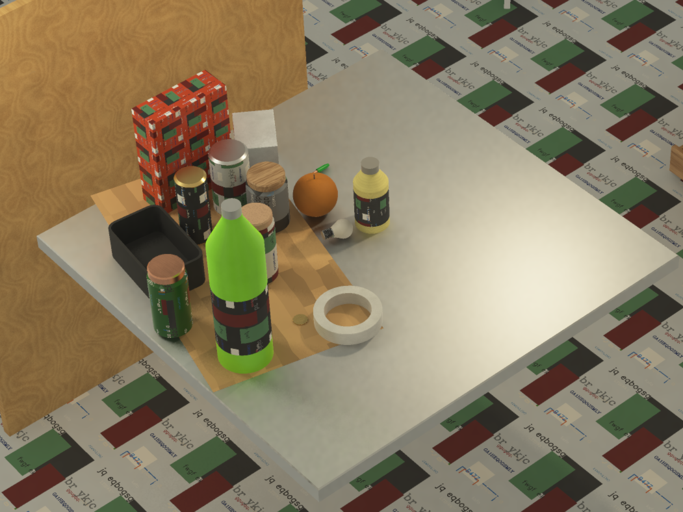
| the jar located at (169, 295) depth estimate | 3.4 m |
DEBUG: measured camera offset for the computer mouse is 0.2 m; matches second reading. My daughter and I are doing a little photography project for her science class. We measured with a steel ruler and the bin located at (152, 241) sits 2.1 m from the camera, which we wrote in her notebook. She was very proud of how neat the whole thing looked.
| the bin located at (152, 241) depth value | 2.1 m |
